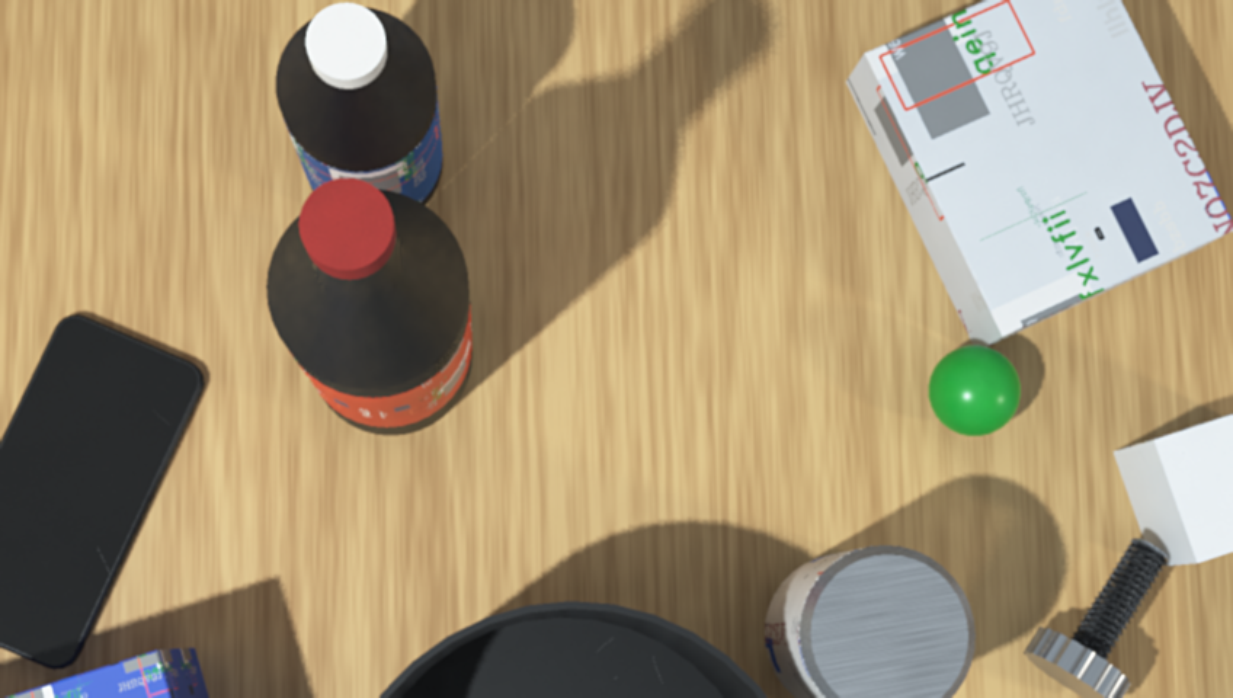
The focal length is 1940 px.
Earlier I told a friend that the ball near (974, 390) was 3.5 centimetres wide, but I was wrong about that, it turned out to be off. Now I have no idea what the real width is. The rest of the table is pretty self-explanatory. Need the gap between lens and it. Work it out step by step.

Physical size ≈ 4.2 cm
Opposite edges: (928, 391), (1019, 391)
Apparent size = 1019 − 928 = 91 px
Depth = focal length × physical size / apparent size = 1940 × 4.2 / 91 = 89.5 cm
